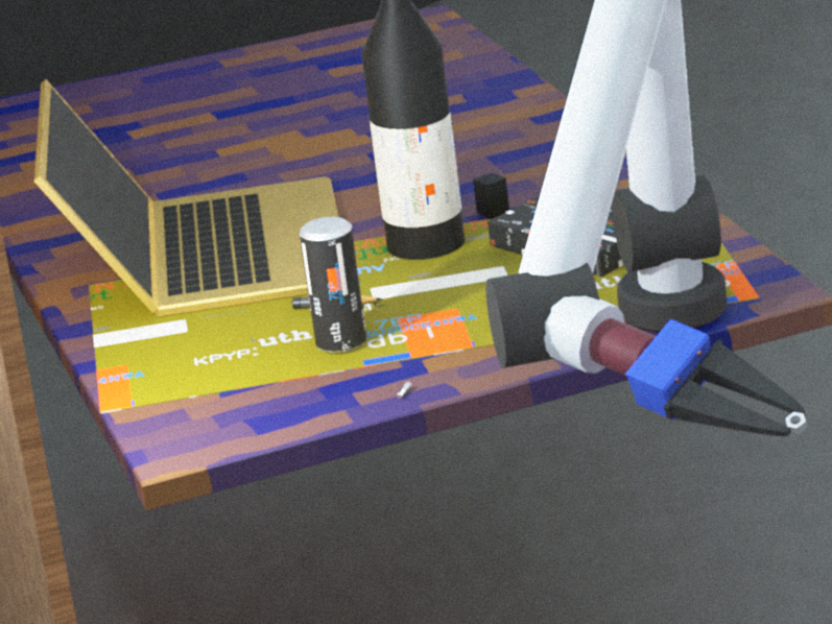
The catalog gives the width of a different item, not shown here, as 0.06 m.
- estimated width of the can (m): 0.05
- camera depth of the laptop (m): 2.99
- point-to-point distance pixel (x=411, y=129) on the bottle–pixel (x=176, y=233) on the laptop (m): 0.34
